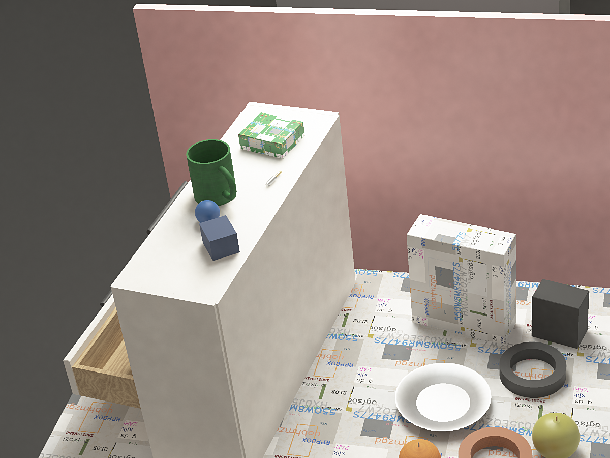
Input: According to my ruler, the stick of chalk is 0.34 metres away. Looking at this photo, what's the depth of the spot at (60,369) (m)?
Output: Maybe 3.42 metres.
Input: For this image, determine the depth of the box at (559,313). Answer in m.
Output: It's roughly 2.15 metres from the lens.
